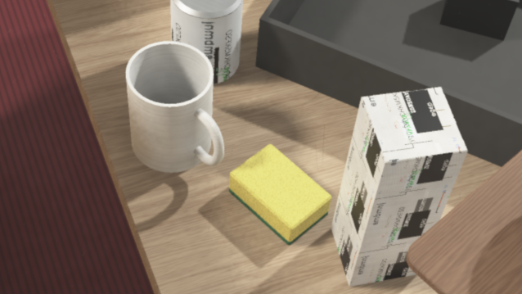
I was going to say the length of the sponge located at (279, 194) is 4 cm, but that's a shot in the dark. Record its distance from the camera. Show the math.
True size ≈ 9.3 cm
Opposite edges: (245, 162), (314, 225)
Apparent size = √((314 − 245)² + (225 − 162)²) = 93 px
Focal length ≈ 940 px
Distance from the camera = focal length × true size / apparent size = 940 × 9.3 / 93 = 94.0 cm
